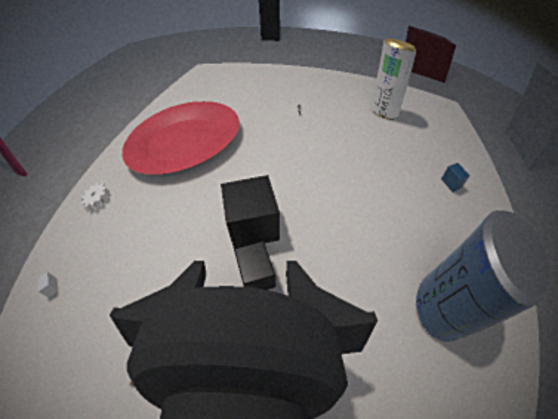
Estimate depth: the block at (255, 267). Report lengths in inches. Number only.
7.7
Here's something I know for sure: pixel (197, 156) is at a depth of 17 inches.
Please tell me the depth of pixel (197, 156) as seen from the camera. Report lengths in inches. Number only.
17
